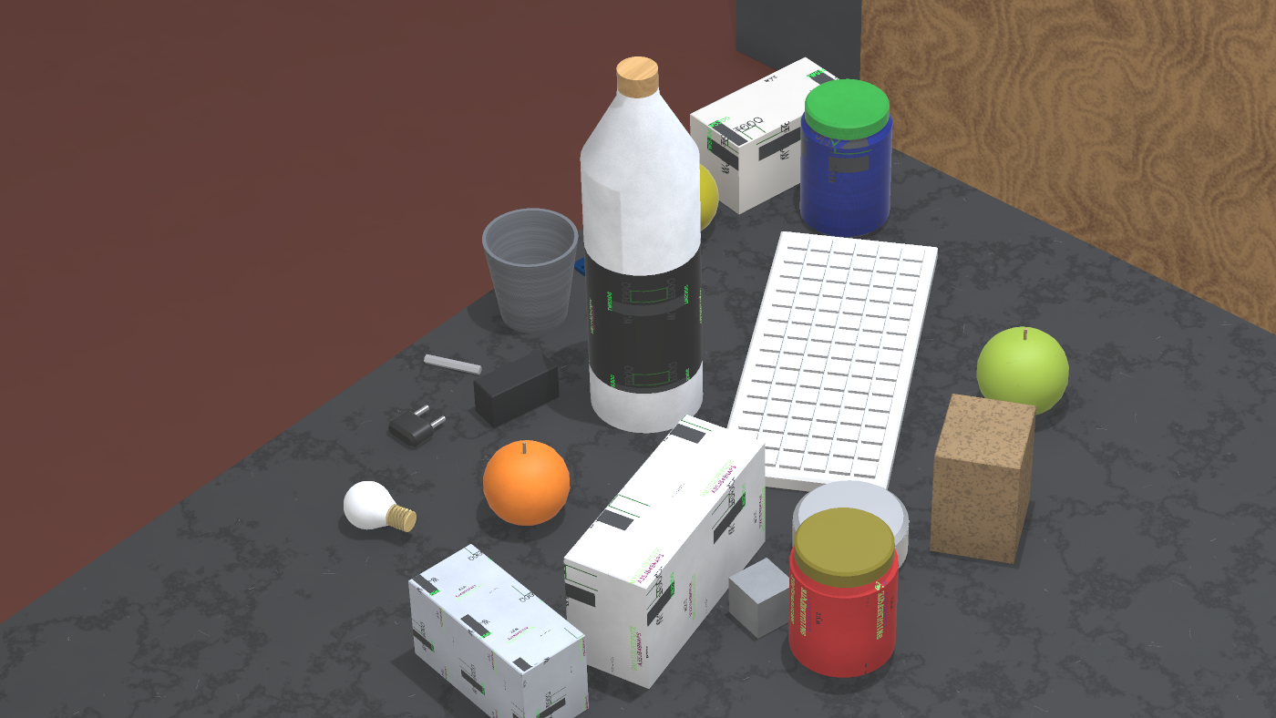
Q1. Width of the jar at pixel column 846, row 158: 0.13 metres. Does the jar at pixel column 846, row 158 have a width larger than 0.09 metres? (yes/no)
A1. yes

